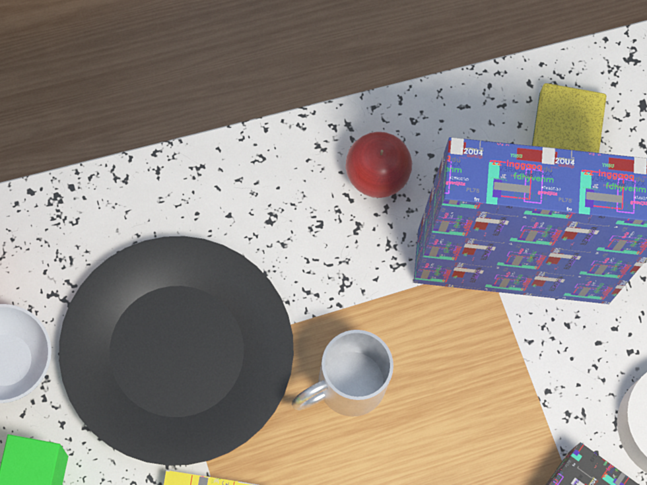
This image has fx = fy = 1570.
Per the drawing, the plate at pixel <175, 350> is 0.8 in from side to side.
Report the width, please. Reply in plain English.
About 0.8 feet, going by the photo. Is 0.8 in a typo?

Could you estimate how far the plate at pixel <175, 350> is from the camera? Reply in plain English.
That's 5.4 feet.

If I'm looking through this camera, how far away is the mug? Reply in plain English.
Depth: 5.3 feet.

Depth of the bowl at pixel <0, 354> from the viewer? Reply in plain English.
It's 5.4 feet away.

